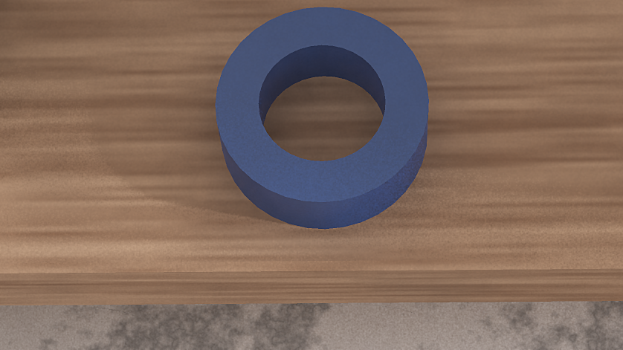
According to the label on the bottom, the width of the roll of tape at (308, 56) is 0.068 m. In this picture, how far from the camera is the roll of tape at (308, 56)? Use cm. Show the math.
Real span = 6.8 cm (as stated)
Edge pixels: (216, 117), (427, 117)
Apparent span = 427 − 216 = 211 px
Focal length ≈ 2000 px
Distance = focal length × real span / apparent span = 2000 × 6.8 / 211 = 64.5 cm
